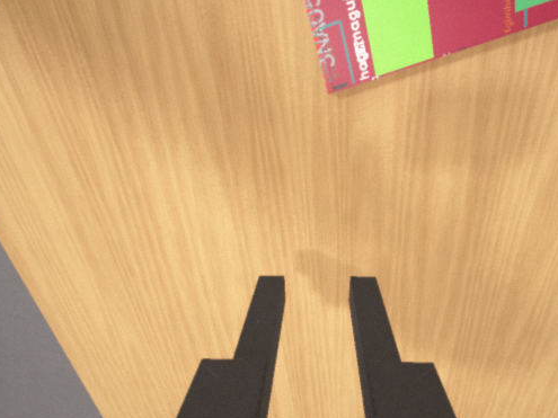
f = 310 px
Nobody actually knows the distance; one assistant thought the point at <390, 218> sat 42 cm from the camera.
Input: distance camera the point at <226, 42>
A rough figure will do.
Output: ~17 cm
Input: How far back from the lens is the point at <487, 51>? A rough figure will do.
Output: ~15 cm
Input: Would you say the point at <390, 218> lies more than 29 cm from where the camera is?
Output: no
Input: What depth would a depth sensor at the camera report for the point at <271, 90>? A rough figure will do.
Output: ~18 cm
